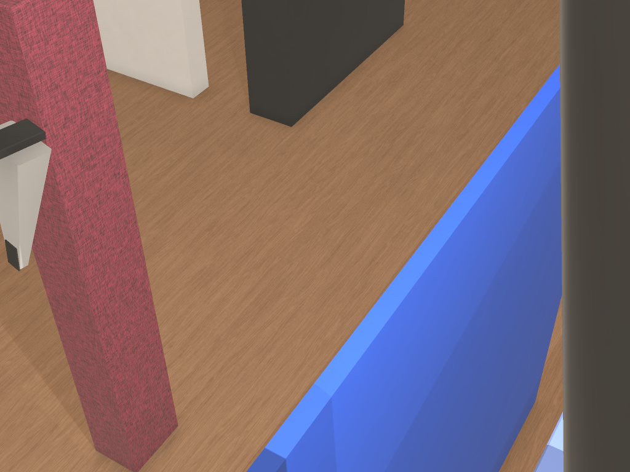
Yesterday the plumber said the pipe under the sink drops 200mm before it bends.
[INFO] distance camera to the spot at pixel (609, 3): 236mm
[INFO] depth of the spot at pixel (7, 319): 2223mm
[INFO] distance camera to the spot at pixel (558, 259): 1567mm
